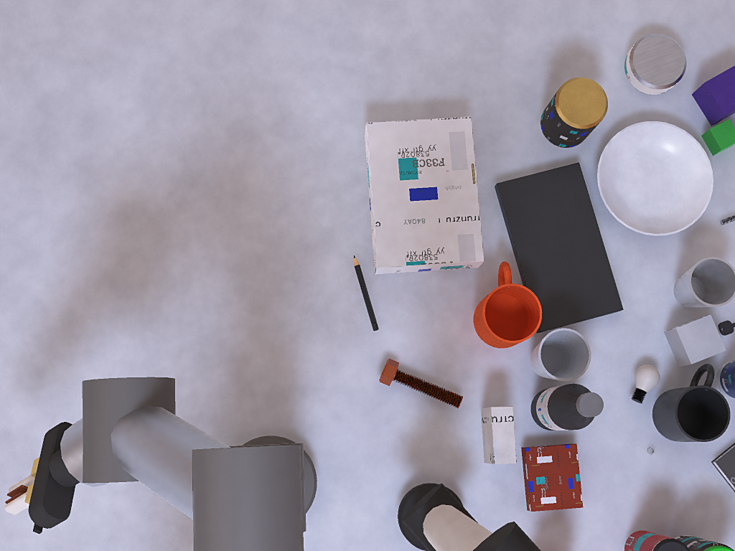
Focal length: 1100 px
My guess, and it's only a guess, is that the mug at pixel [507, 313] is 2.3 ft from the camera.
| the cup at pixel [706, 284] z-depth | 5.2 ft |
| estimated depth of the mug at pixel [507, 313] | 5.2 ft |
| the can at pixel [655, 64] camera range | 5.3 ft |
